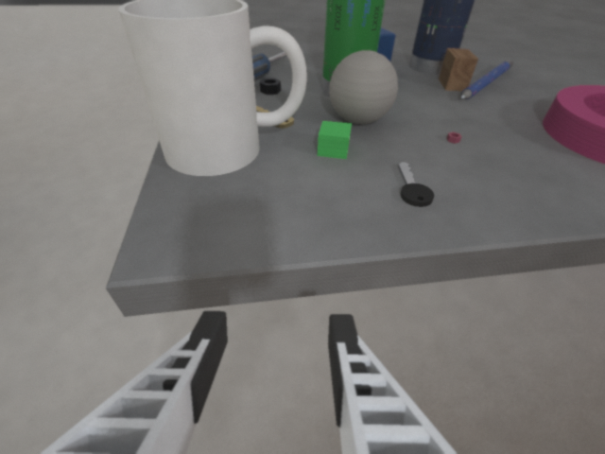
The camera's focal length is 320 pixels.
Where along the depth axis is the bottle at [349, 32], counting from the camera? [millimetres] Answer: About 286mm
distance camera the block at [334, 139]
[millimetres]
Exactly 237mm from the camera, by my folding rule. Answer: 237mm
